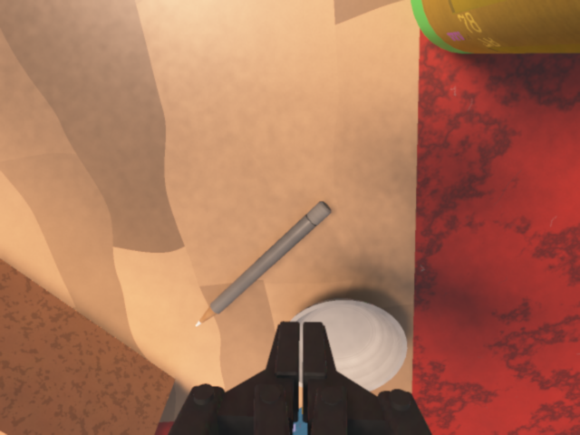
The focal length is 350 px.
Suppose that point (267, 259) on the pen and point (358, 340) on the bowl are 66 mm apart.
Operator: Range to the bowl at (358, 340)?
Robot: 175 mm from the camera.
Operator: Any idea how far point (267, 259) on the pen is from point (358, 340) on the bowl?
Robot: Straight line: 66 mm.
